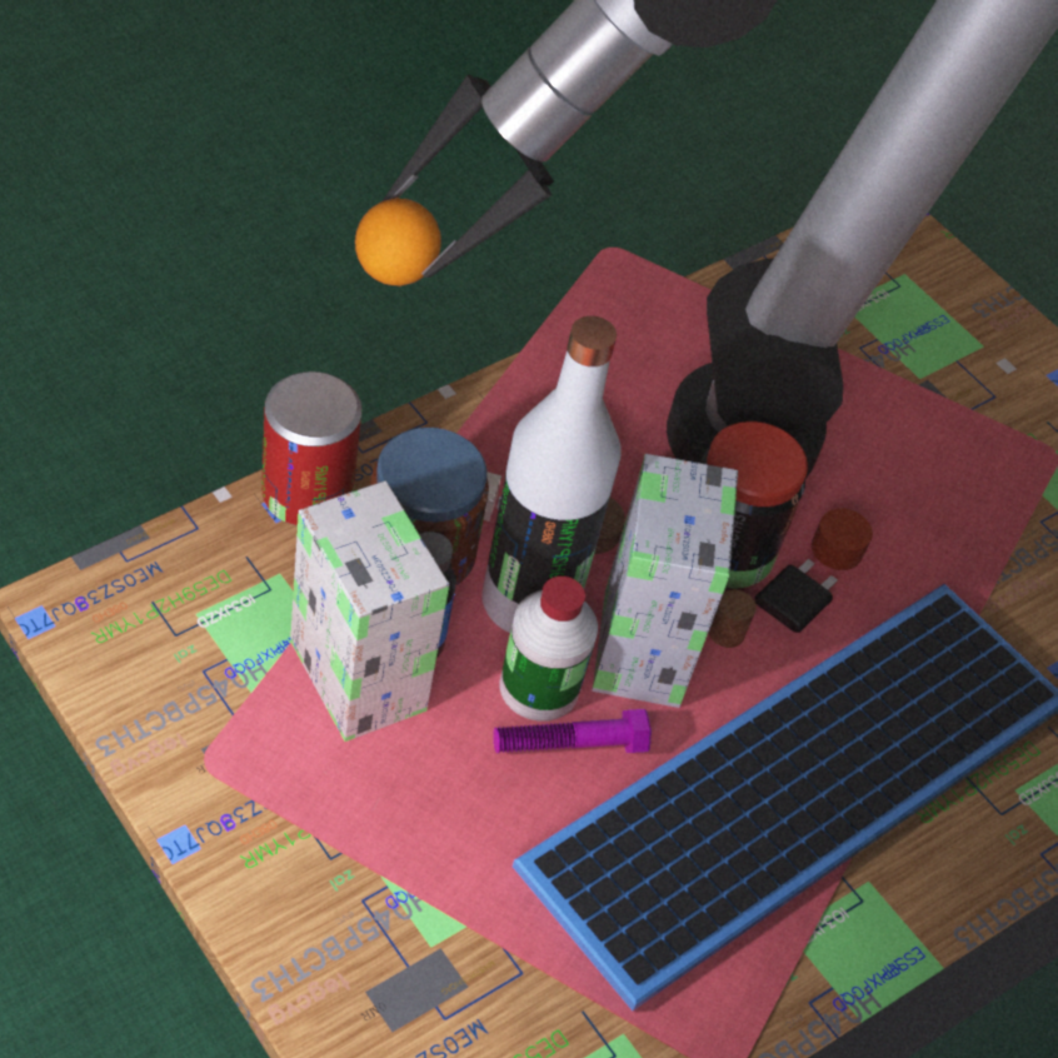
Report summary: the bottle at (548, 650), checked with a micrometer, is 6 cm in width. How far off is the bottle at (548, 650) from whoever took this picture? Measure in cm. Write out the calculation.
Real span = 6.0 cm (your figure)
Endpoints: (509, 638), (589, 658)
Span in pixels = sqrt((589 - 509)^2 + (658 - 638)^2) = 82 px
Focal length ≈ 1910 px
Distance from the camera = focal length * real span / span in pixels = 1910 * 6.0 / 82 = 139.8 cm
